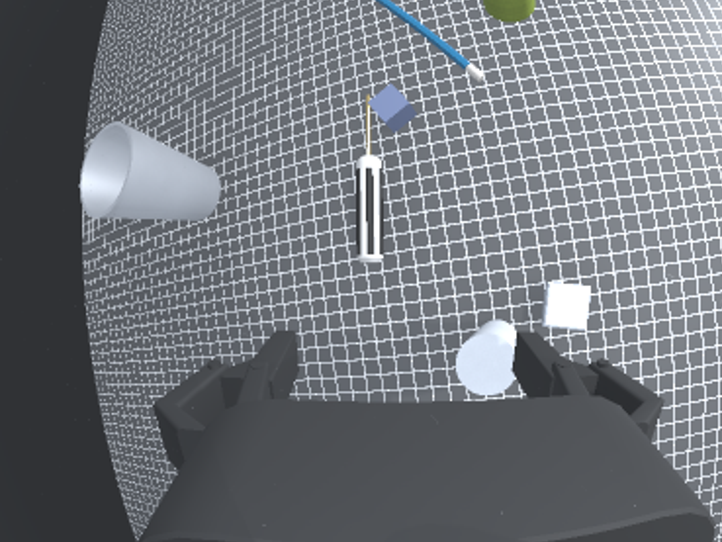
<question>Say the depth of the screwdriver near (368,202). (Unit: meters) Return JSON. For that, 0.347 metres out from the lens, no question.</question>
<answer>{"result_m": 0.347}</answer>
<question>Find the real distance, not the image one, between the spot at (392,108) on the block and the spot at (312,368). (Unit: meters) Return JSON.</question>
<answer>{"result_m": 0.247}</answer>
